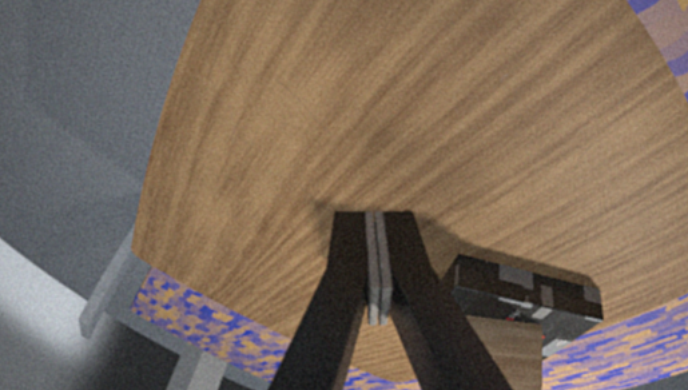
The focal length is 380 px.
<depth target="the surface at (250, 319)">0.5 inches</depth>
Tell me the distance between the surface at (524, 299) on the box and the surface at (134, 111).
55.2 inches
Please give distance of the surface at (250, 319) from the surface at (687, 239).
17.5 inches
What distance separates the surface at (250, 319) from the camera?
0.5 inches can't be right. It looks like about 17.3 inches.
